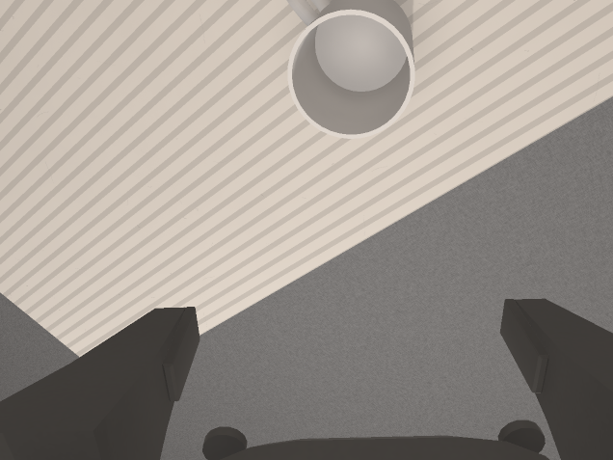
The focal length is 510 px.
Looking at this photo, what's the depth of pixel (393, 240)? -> roughly 158.9 cm
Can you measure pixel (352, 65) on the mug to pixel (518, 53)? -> roughly 13.2 cm
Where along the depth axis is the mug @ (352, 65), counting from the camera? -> roughly 42.4 cm
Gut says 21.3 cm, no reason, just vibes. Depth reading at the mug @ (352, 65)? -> roughly 42.4 cm
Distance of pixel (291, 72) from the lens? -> roughly 33.3 cm
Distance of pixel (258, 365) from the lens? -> roughly 197.2 cm
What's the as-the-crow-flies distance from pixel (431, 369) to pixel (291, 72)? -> roughly 169.4 cm
